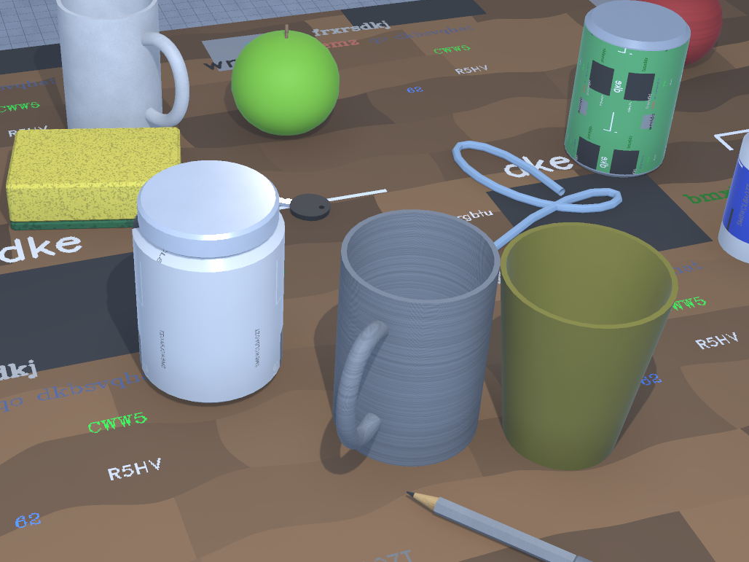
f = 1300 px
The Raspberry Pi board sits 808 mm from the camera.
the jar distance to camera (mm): 681
